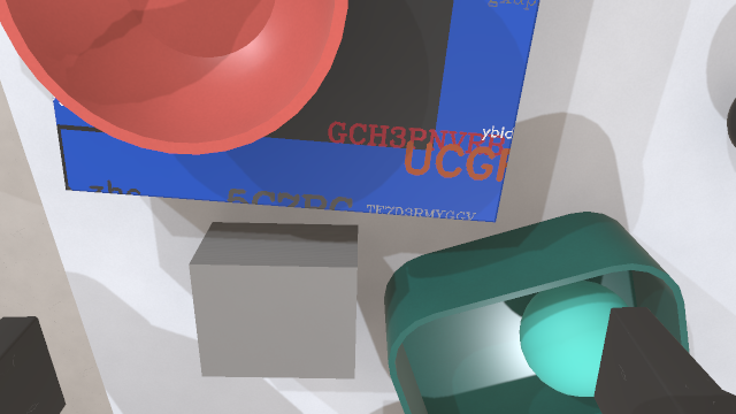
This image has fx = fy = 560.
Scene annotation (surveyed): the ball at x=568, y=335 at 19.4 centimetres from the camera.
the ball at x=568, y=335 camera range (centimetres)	19.4
